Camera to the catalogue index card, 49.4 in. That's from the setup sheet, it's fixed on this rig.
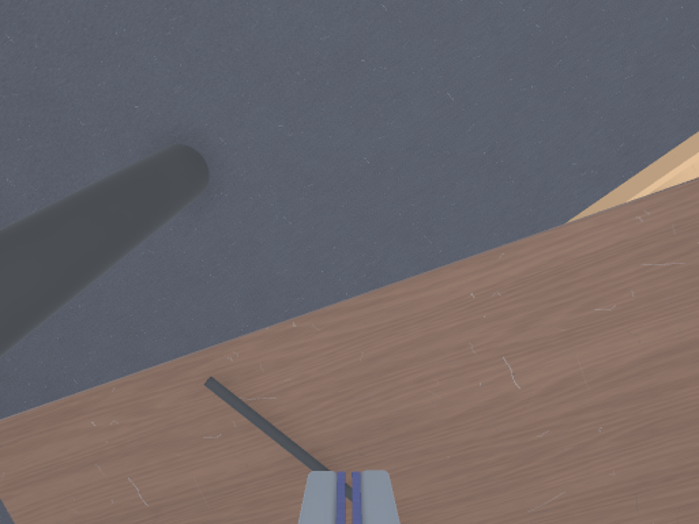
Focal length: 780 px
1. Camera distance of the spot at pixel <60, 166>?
That's 46.9 in.
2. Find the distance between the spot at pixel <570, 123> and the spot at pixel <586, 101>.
It's about 1.5 in.
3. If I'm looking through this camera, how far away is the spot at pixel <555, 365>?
The camera is 13.8 in from the spot at pixel <555, 365>.
